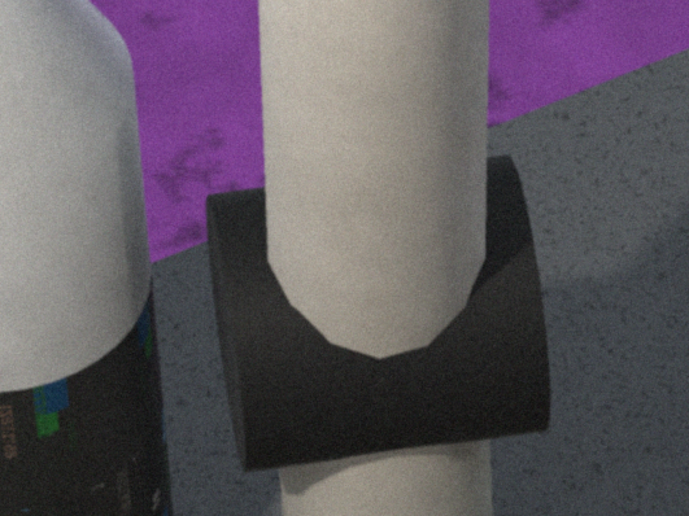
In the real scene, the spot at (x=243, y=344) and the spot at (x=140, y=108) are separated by 1.69 m, point to point.
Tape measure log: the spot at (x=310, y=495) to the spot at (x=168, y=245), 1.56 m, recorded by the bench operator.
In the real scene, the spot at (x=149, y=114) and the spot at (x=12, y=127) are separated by 1.7 m, point to point.
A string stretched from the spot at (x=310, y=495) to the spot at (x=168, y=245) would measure 1.56 m.
